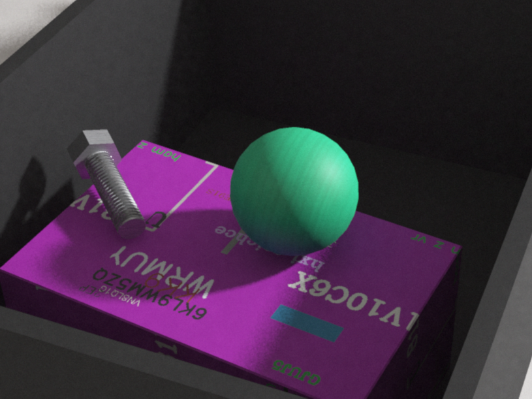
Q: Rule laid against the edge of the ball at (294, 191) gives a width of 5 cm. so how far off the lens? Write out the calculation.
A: Physical size ≈ 5.0 cm (from the question)
Edge pixels: (230, 191), (358, 191)
Size in pixels = 358 - 230 = 128 px
Focal length ≈ 1110 px
Depth = focal length · physical size / size in pixels = 1110 · 5.0 / 128 = 43.4 cm
